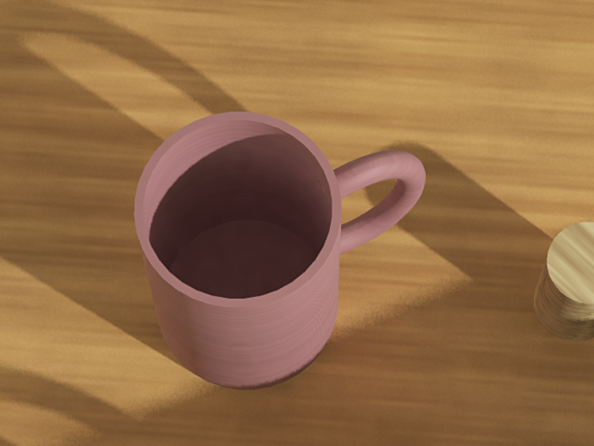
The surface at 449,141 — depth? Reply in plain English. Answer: The depth is 83.6cm.
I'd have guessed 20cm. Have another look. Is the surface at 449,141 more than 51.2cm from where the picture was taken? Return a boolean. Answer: True
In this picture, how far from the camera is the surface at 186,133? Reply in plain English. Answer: That's 72.3cm.
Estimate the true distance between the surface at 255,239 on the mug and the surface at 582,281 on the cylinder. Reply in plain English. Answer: About 12.9cm, straight-line.
